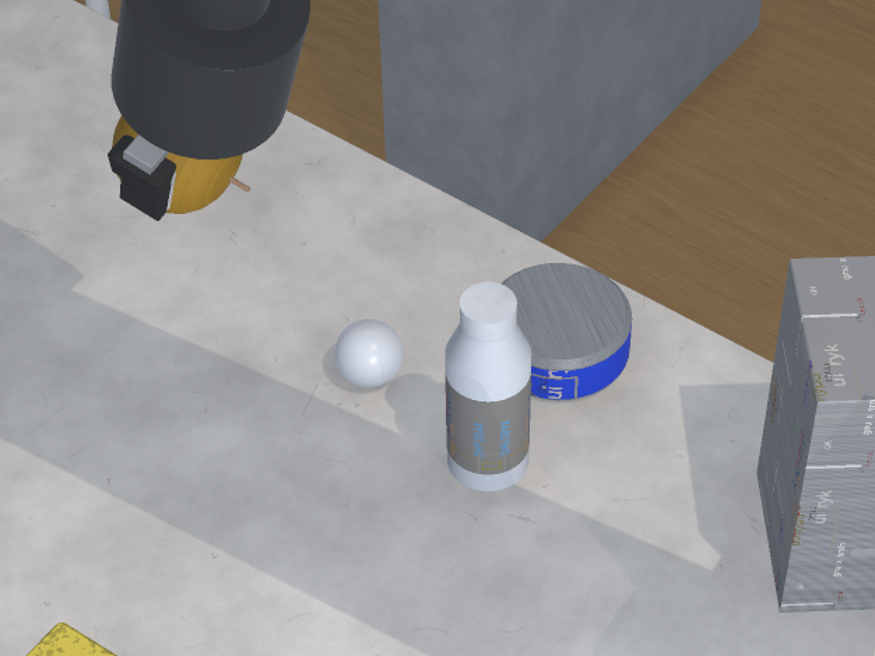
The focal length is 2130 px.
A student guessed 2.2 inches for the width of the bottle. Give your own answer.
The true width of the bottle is 1.8 inches.
